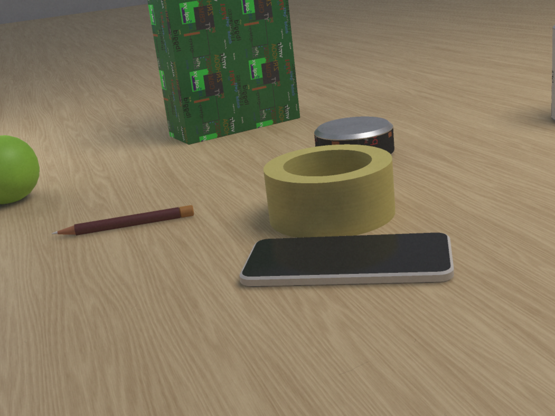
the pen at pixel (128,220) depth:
66.9 cm
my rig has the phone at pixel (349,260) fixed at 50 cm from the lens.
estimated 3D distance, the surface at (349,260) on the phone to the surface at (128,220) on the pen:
22.1 cm
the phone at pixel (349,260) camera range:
50 cm
